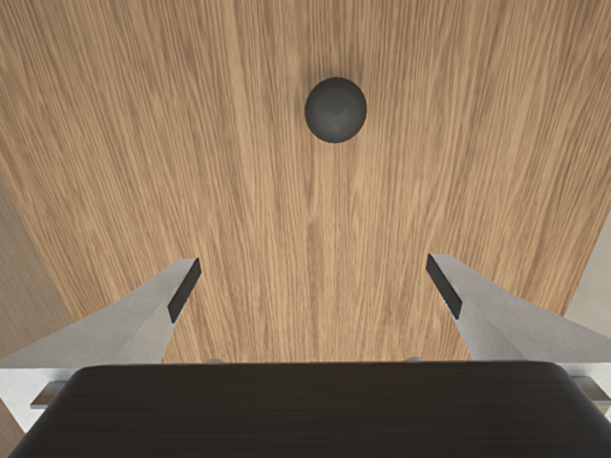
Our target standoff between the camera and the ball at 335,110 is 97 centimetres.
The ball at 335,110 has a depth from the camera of 19.6 centimetres.
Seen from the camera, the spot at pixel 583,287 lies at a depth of 63.1 centimetres.
